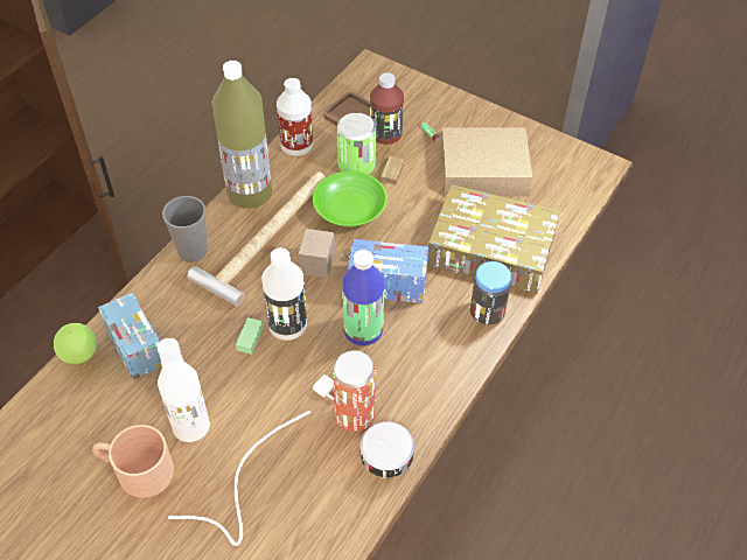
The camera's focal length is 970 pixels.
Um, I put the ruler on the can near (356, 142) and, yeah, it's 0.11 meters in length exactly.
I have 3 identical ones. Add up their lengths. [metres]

0.33 meters

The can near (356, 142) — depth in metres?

1.84 meters

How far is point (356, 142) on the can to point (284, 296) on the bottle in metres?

0.4 meters

